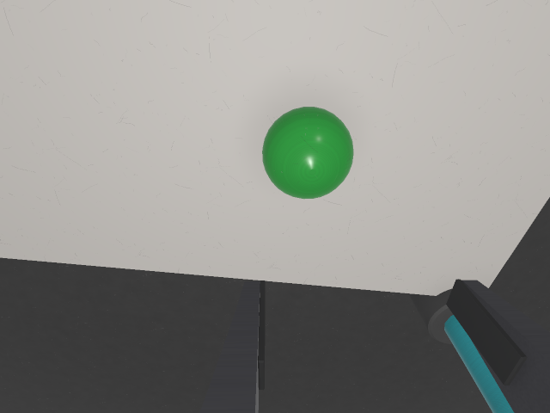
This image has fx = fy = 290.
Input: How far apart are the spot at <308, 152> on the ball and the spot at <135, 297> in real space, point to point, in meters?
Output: around 1.462 metres
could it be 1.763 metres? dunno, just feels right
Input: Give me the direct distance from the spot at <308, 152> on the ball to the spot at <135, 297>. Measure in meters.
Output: around 1.462 metres
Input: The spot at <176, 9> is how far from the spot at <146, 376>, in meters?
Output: around 2.019 metres
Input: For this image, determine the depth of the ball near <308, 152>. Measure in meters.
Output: around 0.202 metres
